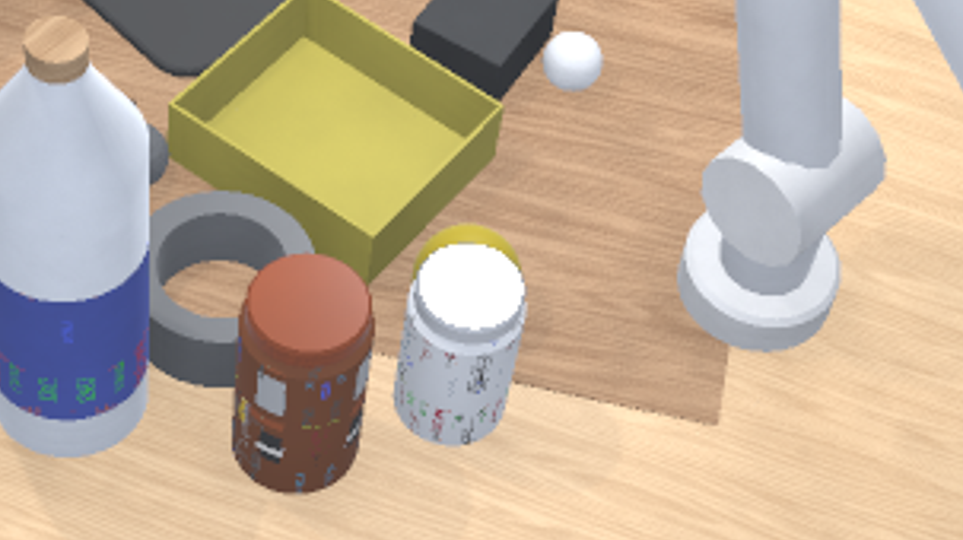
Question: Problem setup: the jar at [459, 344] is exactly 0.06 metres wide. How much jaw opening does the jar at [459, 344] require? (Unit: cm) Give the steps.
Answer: Physical span ≈ 6.0 cm, as given
There's nothing to calculate: the width is 6.0 cm.
